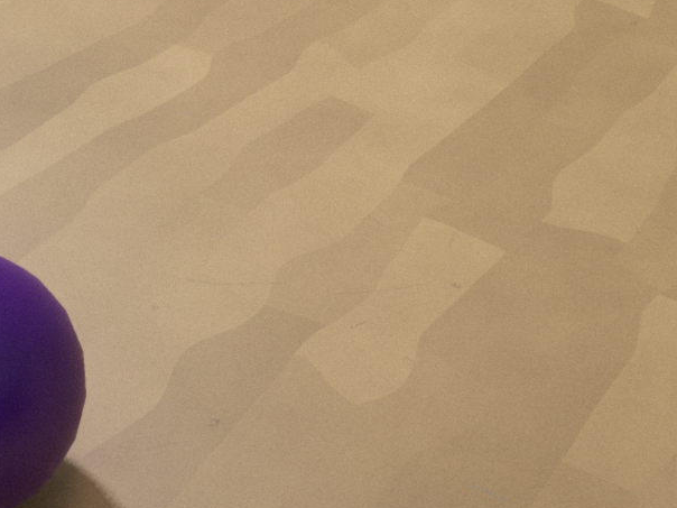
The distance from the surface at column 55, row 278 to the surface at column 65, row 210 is 26 mm.
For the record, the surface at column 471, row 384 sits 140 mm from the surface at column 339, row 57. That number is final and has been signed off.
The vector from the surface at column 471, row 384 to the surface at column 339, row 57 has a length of 140 mm.
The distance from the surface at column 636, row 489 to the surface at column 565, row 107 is 141 mm.
